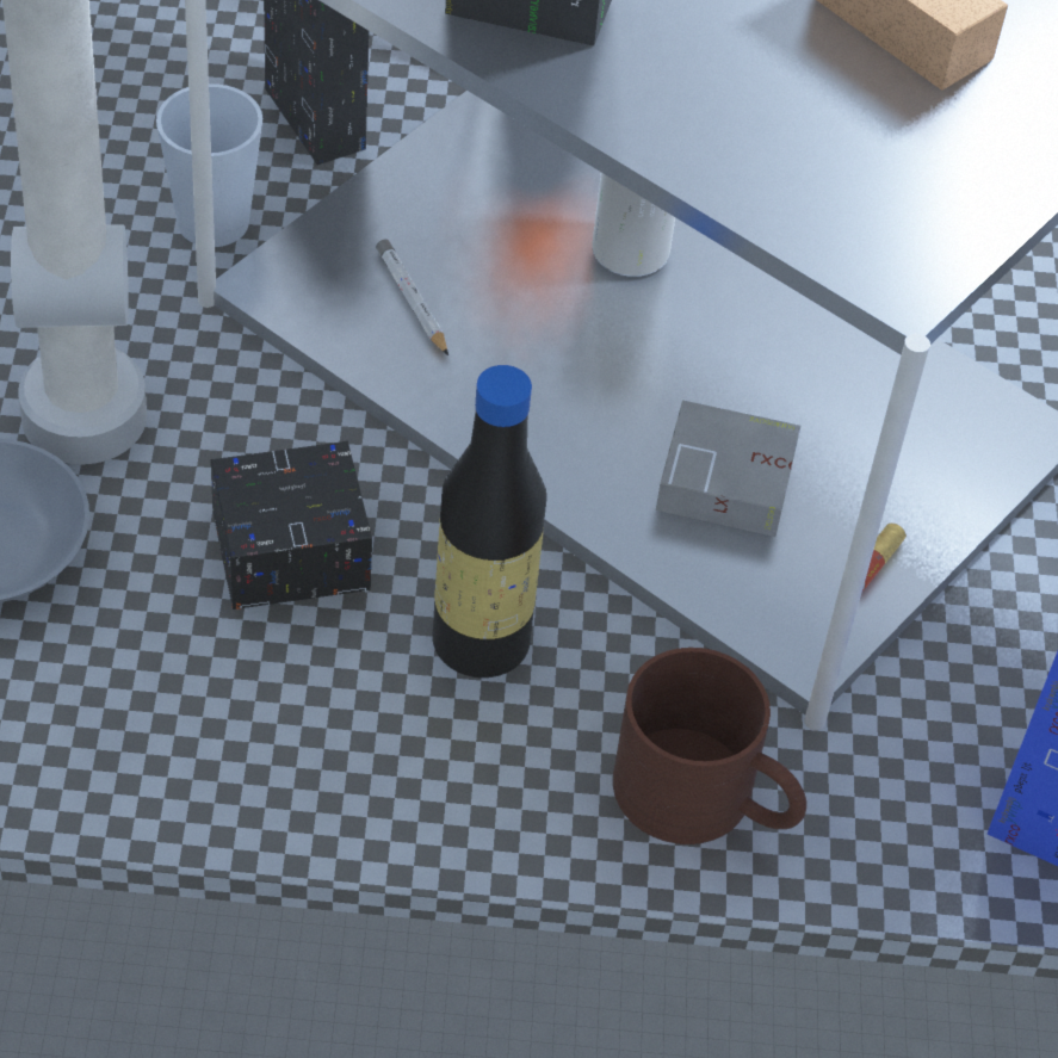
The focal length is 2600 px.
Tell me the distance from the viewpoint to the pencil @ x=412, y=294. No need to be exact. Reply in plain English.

Roughly 1.7 metres from the viewpoint.

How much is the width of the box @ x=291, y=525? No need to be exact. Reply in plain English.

roughly 0.1 metres

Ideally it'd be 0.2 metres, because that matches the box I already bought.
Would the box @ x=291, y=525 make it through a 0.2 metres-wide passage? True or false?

True

